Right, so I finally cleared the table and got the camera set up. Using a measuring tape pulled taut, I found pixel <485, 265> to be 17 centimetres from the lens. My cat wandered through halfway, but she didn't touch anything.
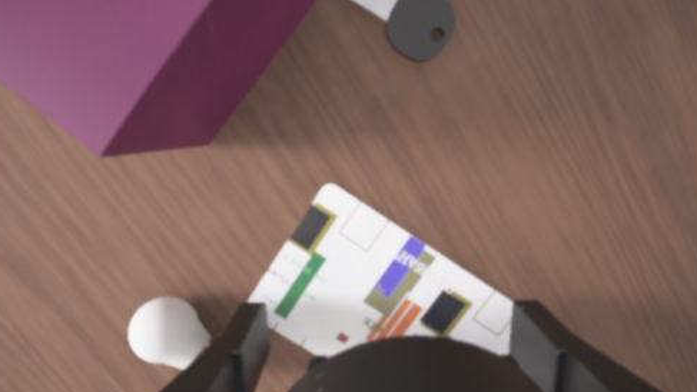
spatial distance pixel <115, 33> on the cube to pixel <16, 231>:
13.3 centimetres.
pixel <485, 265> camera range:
17 centimetres.
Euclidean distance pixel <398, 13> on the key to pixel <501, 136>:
6.3 centimetres.
